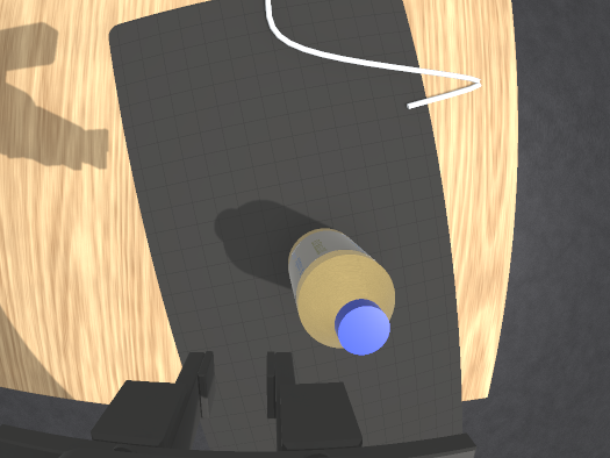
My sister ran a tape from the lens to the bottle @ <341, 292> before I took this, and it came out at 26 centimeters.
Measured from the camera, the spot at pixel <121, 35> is 35 centimeters away.
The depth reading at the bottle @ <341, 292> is 26 centimeters.
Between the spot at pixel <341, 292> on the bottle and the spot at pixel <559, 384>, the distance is 159 centimeters.
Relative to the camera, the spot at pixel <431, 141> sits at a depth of 39 centimeters.
